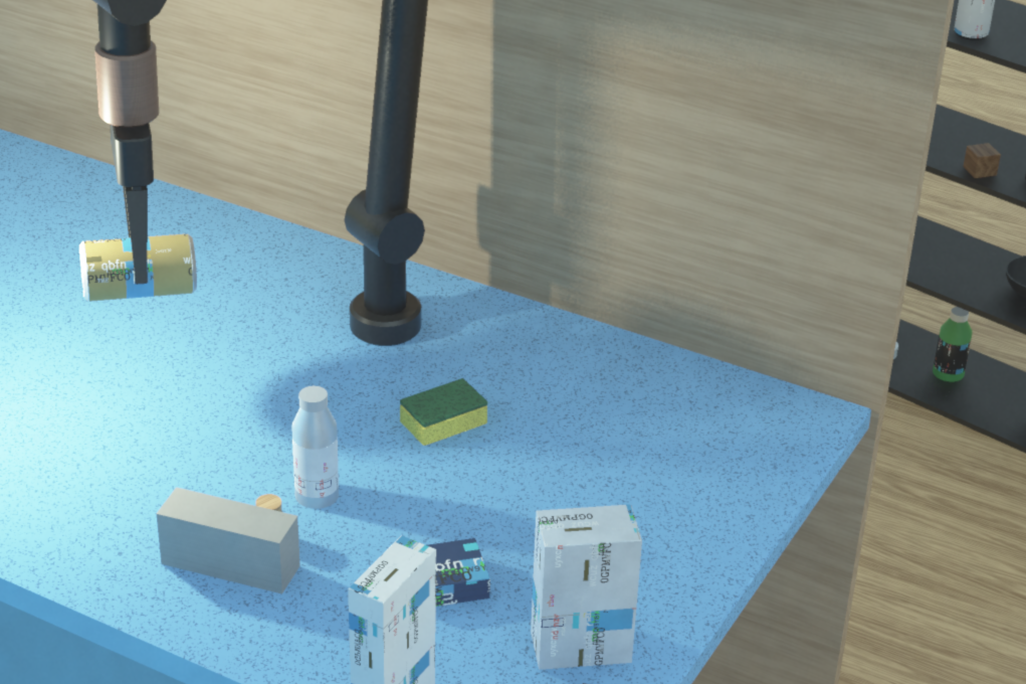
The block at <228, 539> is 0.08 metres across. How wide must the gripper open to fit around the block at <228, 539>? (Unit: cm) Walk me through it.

Actual size = 8.0 cm, as given
So the width is 8.0 cm.
